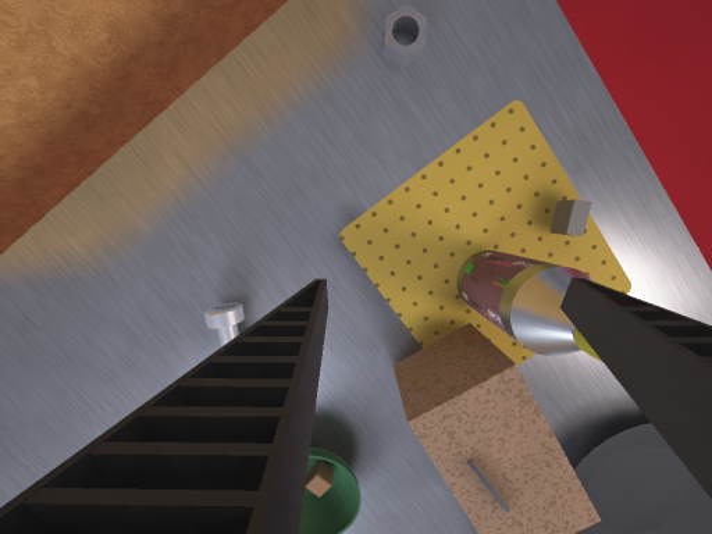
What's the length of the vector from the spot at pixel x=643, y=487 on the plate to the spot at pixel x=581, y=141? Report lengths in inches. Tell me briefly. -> The distance is about 17 inches.
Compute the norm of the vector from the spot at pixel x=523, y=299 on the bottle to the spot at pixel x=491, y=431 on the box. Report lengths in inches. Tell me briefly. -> 5 inches or so.
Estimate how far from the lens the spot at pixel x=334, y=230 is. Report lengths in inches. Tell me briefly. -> The depth is 13 inches.
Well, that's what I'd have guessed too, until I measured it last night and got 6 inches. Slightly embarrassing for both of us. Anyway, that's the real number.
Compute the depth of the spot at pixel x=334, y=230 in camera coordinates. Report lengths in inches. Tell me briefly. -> No need to estimate: it's 6 inches.
